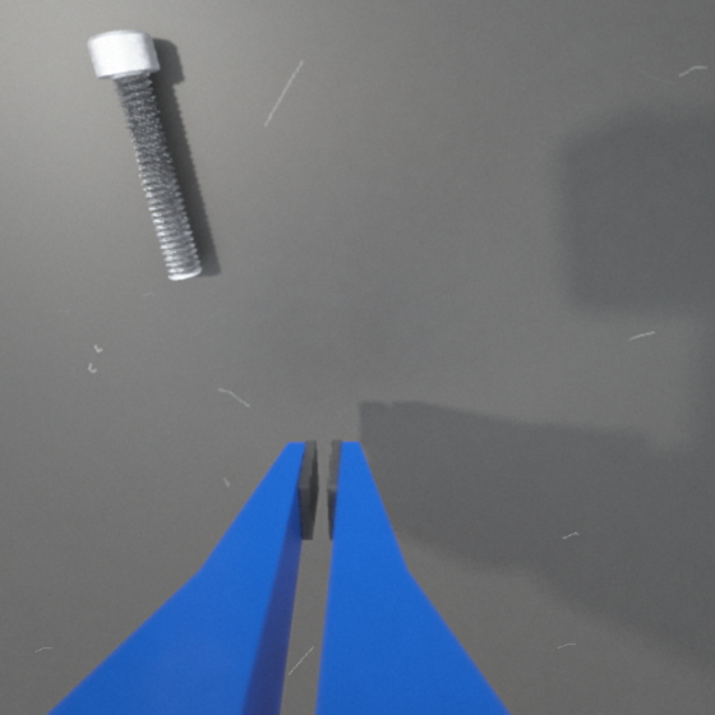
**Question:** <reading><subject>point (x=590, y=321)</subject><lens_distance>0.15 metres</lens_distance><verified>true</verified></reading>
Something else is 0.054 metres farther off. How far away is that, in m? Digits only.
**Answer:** 0.204

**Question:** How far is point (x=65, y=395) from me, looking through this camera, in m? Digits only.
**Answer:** 0.155

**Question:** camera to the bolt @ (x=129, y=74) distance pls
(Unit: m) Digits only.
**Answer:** 0.116

